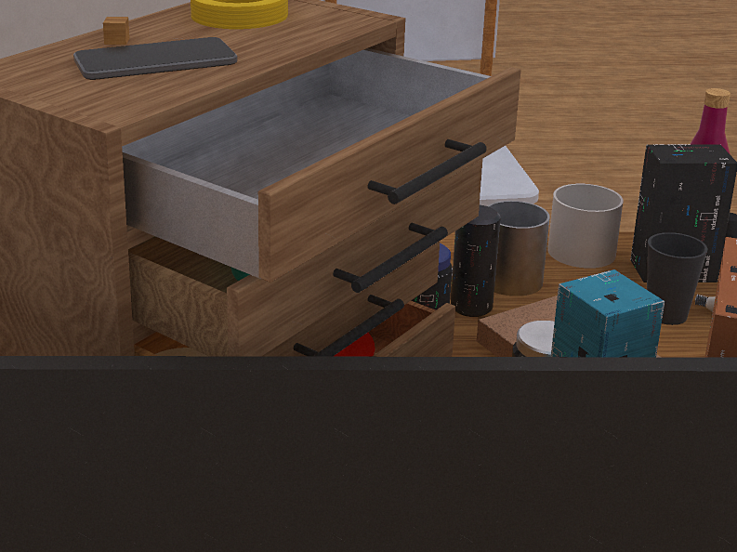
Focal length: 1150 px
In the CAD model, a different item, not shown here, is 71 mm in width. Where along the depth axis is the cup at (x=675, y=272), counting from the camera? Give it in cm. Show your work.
Real size ≈ 5.8 cm
Edge pixels: (647, 278), (698, 279)
Size in pixels = sqrt((698 - 647)^2 + (279 - 278)^2) = 51 px
Distance = focal length * real size / size in pixels = 1150 * 5.8 / 51 = 130.8 cm
